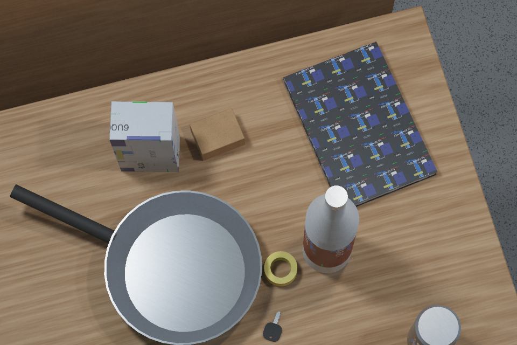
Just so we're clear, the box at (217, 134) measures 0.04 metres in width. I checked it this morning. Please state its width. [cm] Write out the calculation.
Physical span = 4.0 cm (your figure)
No estimate is needed, so the answer is 4.0 cm.
